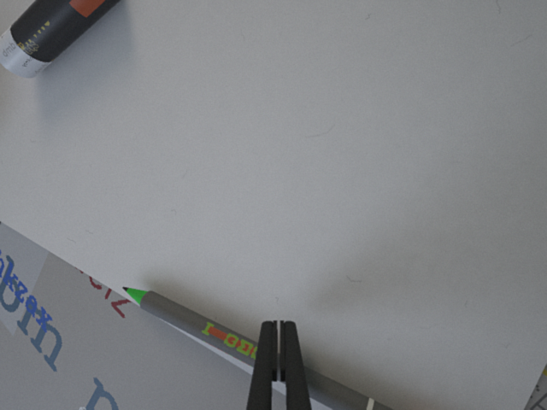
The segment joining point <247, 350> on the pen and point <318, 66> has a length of 111 millimetres.
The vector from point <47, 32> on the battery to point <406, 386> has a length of 211 millimetres.
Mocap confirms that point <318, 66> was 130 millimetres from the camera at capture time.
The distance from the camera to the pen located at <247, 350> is 138 millimetres.
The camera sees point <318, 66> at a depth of 130 millimetres.
